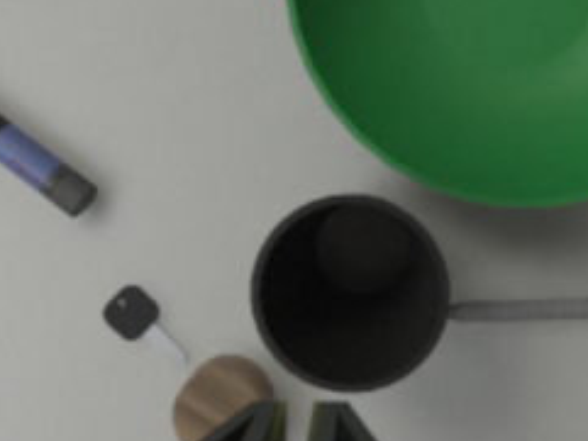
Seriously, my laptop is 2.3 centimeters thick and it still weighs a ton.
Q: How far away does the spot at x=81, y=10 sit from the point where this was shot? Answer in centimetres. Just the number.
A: 38.6
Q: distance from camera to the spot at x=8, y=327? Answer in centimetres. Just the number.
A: 40.9
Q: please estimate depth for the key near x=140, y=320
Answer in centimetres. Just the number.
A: 39.7
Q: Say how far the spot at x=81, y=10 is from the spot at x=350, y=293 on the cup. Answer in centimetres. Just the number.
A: 17
